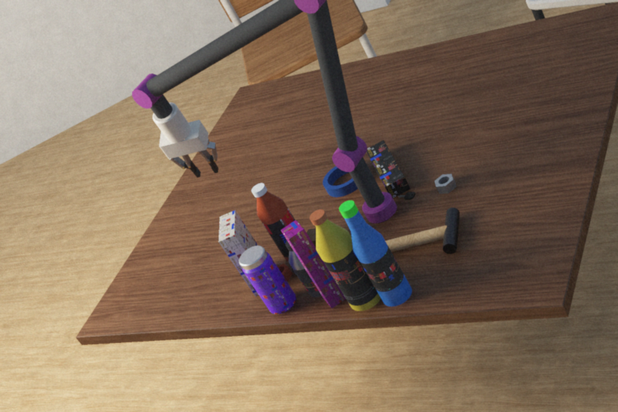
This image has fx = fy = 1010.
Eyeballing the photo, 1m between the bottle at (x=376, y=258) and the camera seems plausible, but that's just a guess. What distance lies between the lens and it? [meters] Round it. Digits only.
1.8
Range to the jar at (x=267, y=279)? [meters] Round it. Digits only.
2
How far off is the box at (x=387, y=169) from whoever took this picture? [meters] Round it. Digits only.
2.2
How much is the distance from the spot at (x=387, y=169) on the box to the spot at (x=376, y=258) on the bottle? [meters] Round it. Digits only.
0.4
